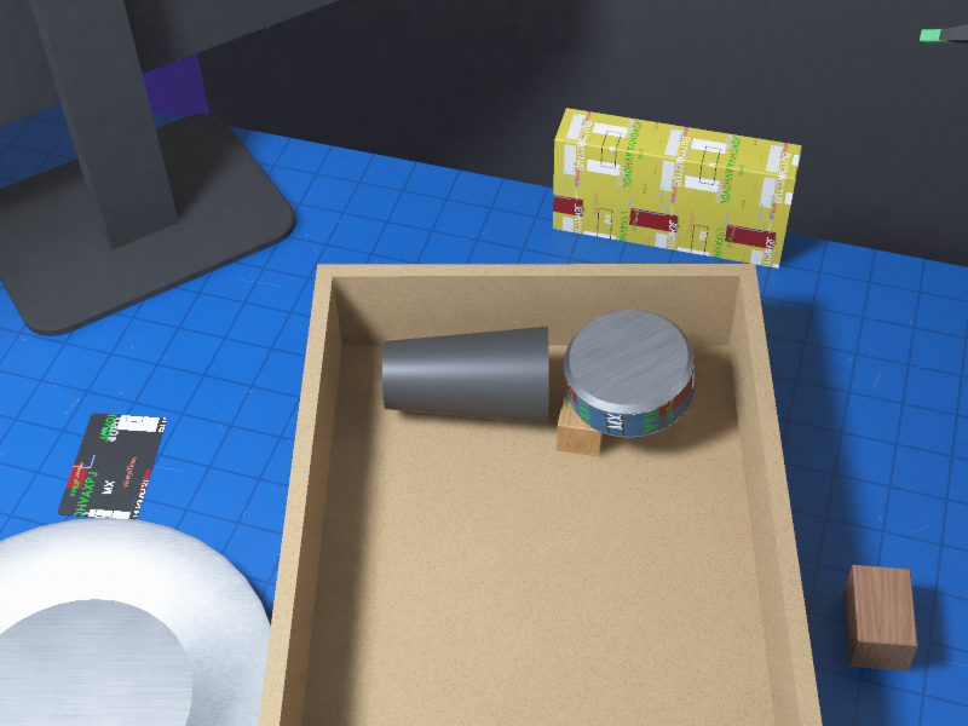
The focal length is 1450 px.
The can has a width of 8.2 centimeters.
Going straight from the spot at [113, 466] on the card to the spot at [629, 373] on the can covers 35.4 centimeters.
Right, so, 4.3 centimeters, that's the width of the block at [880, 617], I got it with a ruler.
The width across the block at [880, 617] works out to 4.3 centimeters.
